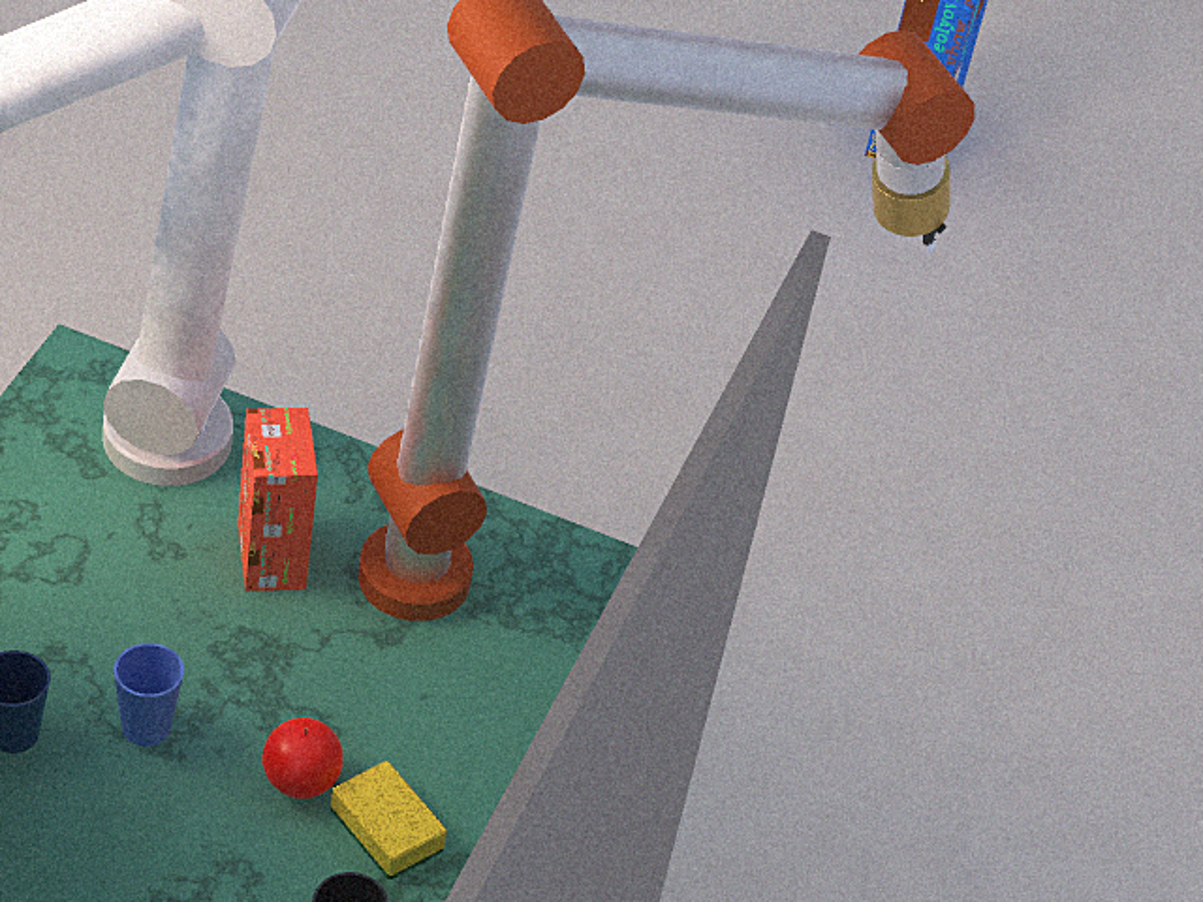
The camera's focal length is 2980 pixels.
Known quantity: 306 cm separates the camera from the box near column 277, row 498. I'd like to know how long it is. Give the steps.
Depth = 306.0 cm (as stated)
Opposite edges: (278, 408), (278, 589)
Size in pixels = 589 − 408 = 181 px
Actual size = depth × size in pixels ÷ focal length = 306.0 × 181 ÷ 2980 = 18.6 cm
